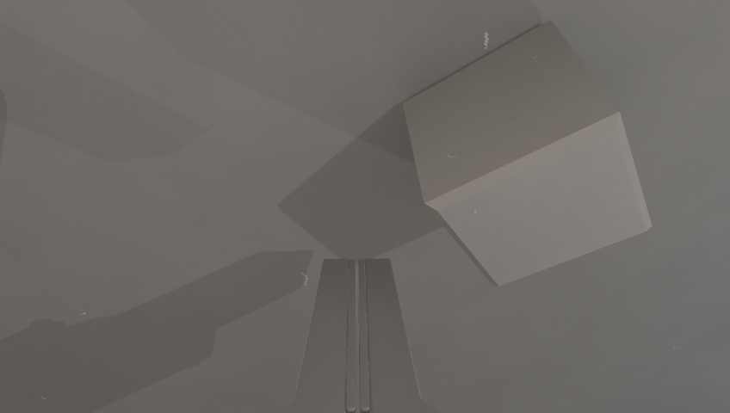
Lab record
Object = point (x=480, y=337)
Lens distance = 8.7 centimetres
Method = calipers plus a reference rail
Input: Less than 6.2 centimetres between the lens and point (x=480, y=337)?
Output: no
